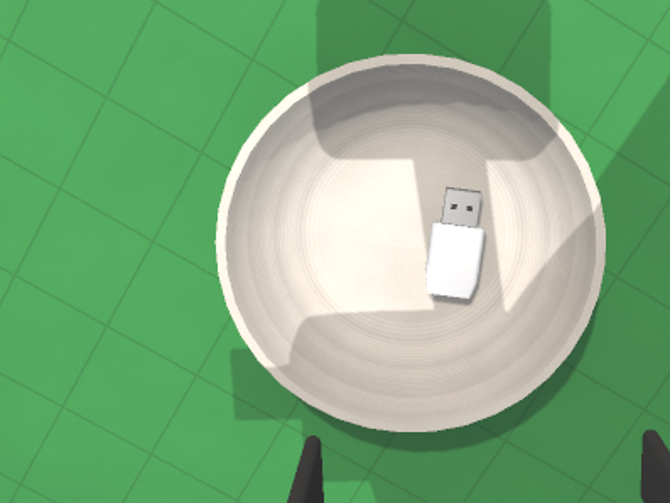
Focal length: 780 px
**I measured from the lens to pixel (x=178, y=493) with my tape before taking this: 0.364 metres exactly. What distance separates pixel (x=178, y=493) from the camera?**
0.364 metres

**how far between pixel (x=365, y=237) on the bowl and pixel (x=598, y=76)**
0.114 metres

